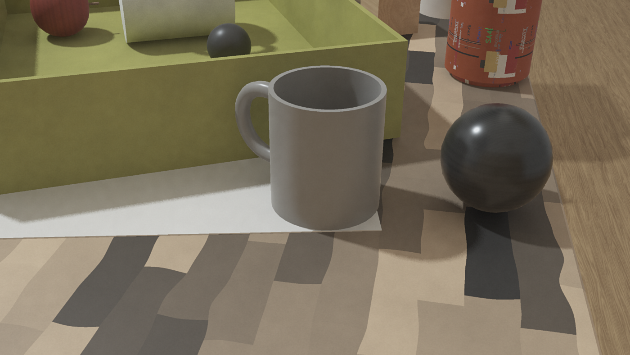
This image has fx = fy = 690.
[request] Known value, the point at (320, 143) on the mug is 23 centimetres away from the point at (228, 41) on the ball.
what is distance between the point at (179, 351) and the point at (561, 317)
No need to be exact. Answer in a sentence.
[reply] The straight-line distance between the point at (179, 351) and the point at (561, 317) is 17 centimetres.
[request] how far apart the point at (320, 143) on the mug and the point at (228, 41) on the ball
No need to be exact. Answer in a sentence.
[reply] The straight-line distance between the point at (320, 143) on the mug and the point at (228, 41) on the ball is 23 centimetres.
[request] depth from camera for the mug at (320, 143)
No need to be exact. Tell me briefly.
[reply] The mug at (320, 143) is at a depth of 34 centimetres.
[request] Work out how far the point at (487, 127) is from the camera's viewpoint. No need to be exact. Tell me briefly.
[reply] The depth at the point at (487, 127) is 36 centimetres.
